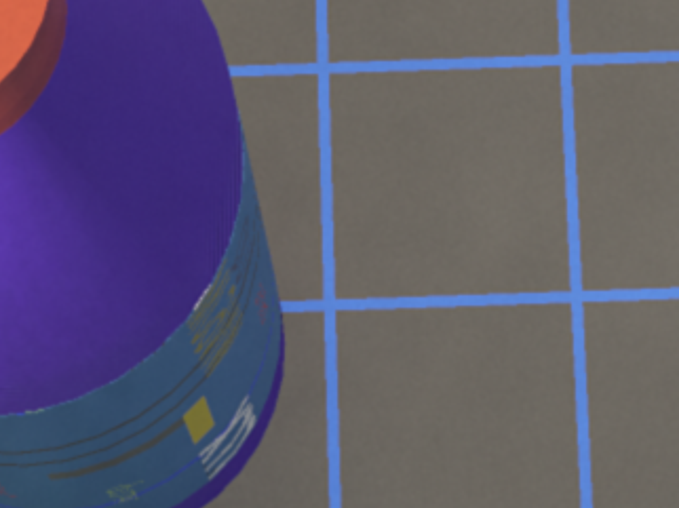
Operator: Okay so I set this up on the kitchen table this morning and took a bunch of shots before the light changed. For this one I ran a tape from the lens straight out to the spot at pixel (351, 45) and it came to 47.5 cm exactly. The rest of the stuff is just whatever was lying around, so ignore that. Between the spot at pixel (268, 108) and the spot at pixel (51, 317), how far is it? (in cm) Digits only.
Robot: 14.2
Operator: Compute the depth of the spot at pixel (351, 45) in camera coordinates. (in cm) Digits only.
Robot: 47.5
